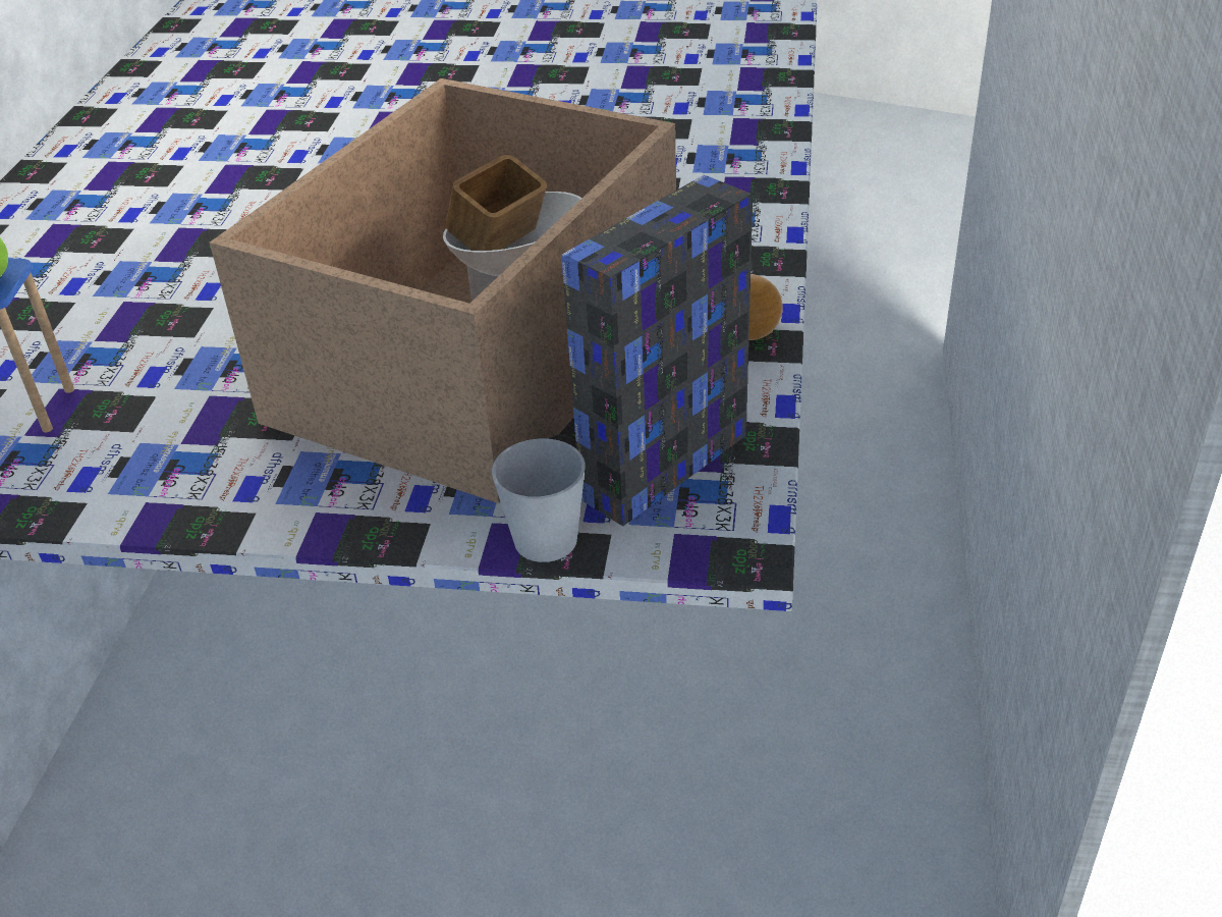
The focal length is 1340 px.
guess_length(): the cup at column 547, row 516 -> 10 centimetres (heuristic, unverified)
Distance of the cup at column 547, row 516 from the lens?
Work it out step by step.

Real size ~ 11.1 cm
Endpoints: (529, 440), (566, 554)
Size in the image = sqrt((566 - 529)**2 + (554 - 440)**2) = 120 px
Depth = focal length * real size / size in the image = 1340 * 11.1 / 120 = 124.0 cm
